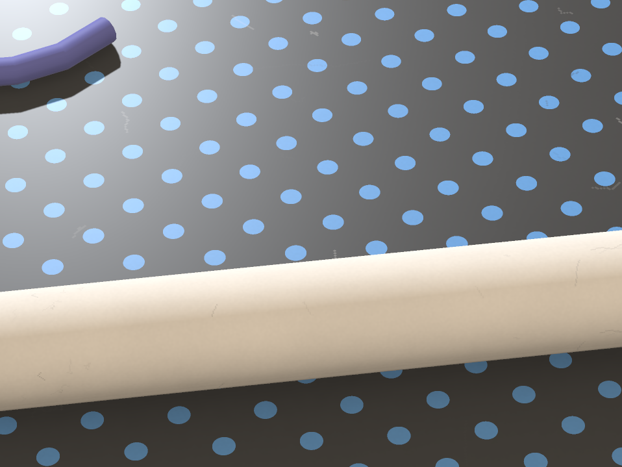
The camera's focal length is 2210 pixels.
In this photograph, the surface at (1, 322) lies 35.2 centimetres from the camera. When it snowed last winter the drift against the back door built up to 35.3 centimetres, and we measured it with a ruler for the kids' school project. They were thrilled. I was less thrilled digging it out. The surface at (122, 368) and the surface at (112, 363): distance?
0.2 centimetres
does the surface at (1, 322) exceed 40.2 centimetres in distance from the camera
nope
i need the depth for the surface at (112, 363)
35.2 centimetres
